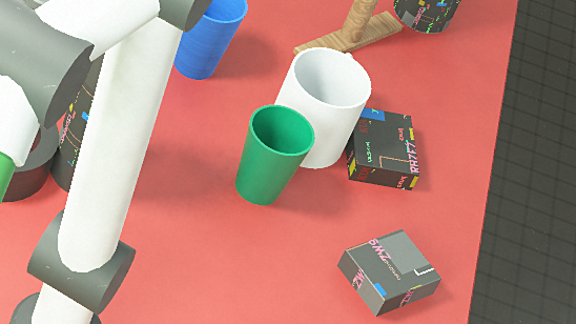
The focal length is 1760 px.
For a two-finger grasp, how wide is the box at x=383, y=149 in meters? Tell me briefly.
Something like 0.08 meters.

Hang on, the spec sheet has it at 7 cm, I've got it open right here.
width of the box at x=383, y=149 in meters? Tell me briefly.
0.07 meters wide.

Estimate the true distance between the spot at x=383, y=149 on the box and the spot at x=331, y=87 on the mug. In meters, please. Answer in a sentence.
I get 0.08 meters.

